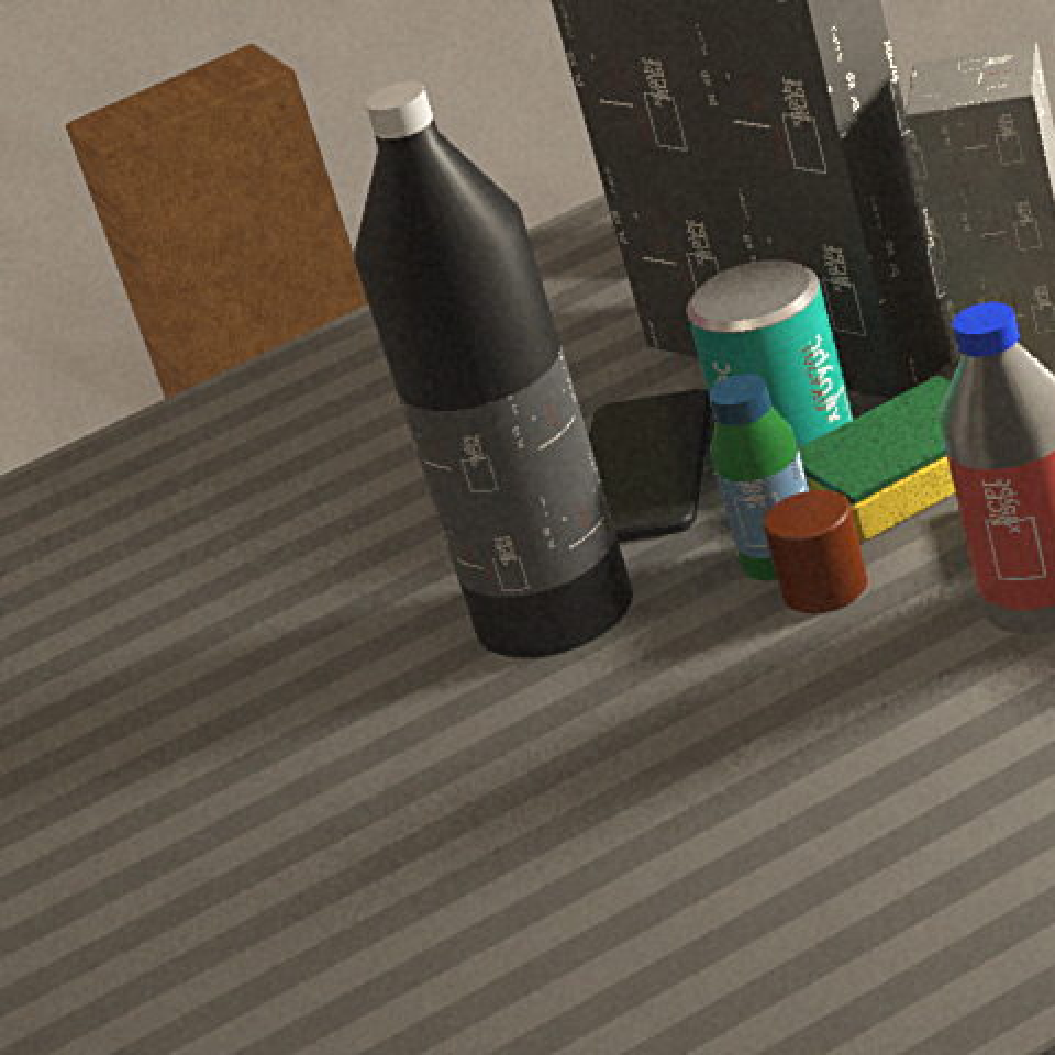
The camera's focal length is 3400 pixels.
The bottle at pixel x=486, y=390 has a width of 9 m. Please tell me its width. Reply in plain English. I think there's been a mix-up: it looks like 9 centimeters, not 9 m.
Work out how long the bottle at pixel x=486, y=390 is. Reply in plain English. around 32 centimeters
